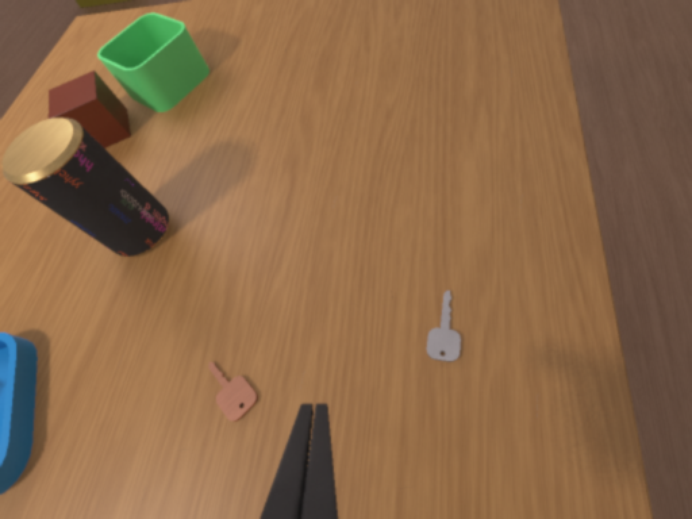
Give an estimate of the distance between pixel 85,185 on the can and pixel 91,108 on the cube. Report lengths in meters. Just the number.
0.189
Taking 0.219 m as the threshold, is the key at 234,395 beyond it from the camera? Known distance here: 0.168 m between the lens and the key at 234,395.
No
